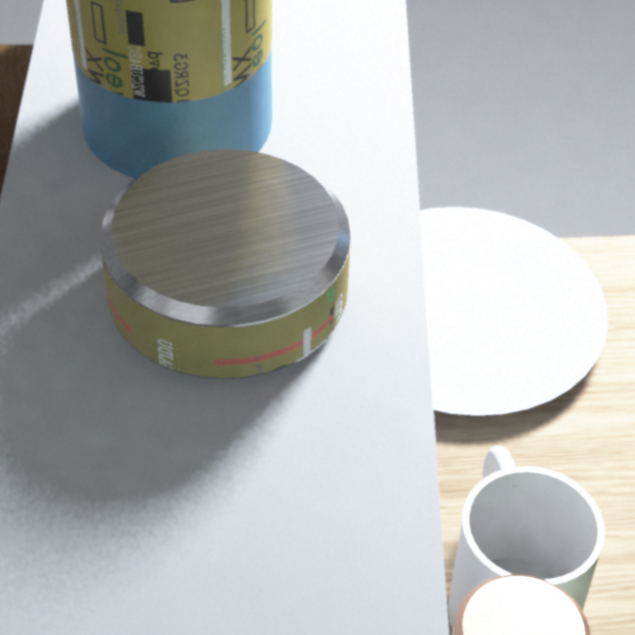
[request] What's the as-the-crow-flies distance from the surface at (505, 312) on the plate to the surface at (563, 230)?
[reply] The straight-line distance between the surface at (505, 312) on the plate and the surface at (563, 230) is 993 millimeters.
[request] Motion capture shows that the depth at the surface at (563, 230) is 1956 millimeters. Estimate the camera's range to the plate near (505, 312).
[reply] The camera is separated from the plate near (505, 312) by 992 millimeters.
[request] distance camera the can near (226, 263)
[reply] Measured from the camera, the can near (226, 263) is 474 millimeters away.
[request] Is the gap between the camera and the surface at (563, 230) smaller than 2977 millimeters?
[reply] yes
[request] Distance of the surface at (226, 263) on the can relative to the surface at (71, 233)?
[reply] From the surface at (226, 263) on the can to the surface at (71, 233) it is 85 millimeters.
